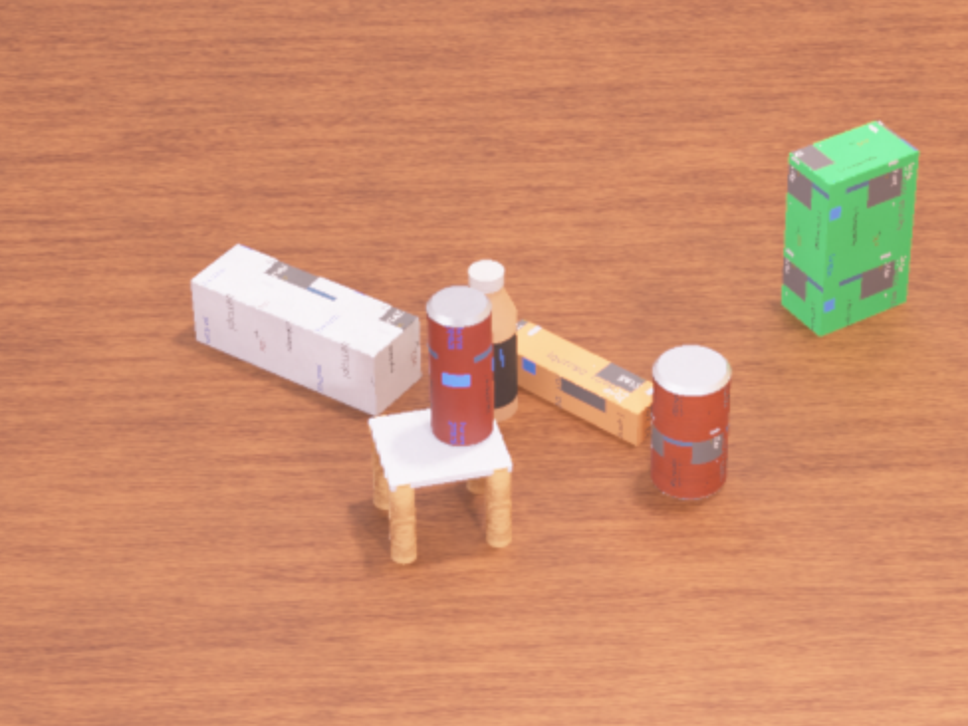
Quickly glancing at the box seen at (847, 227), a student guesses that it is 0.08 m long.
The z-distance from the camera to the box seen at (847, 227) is 2.56 m.
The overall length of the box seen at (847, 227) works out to 0.19 m.
